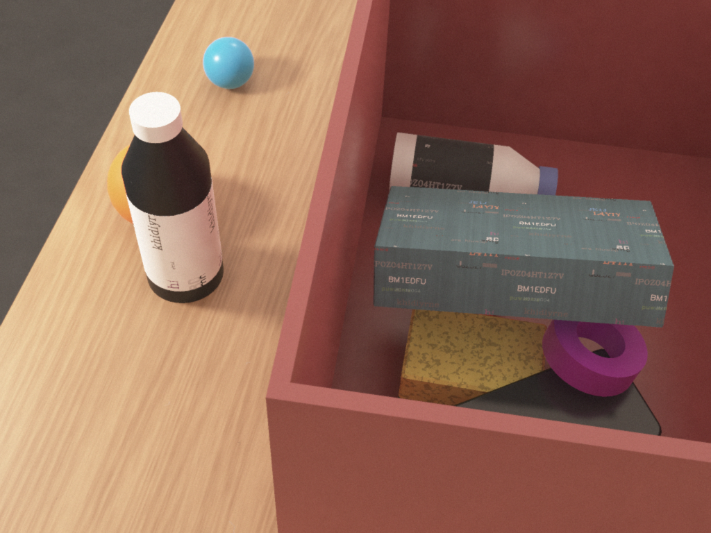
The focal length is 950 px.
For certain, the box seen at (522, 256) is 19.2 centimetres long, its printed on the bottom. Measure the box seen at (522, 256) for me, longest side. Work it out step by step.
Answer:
Actual size ≈ 19.2 cm, as given
There's nothing to calculate: the length is 19.2 cm.
